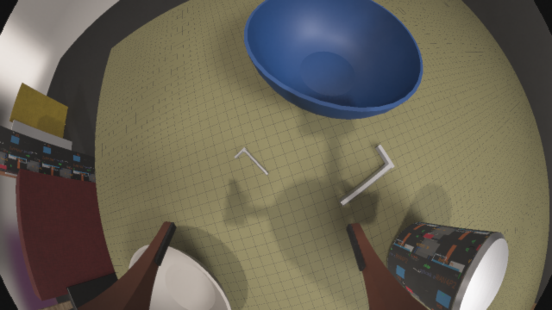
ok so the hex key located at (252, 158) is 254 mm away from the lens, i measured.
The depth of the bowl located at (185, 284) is 220 mm.
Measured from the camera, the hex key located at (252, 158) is 254 mm away.
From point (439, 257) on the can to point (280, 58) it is 334 mm.
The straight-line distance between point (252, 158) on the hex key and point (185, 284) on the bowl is 230 mm.
